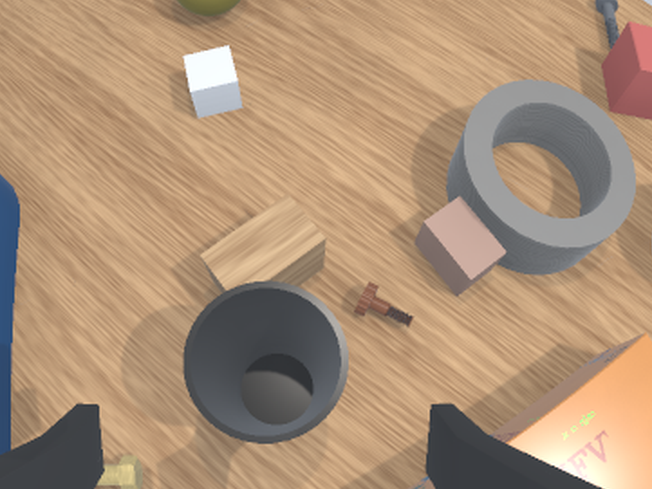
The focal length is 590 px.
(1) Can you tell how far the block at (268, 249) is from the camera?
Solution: 300 mm
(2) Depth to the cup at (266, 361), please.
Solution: 324 mm
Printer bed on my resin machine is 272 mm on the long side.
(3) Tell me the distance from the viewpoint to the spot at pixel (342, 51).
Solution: 405 mm
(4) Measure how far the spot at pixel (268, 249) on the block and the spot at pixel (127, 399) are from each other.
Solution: 120 mm
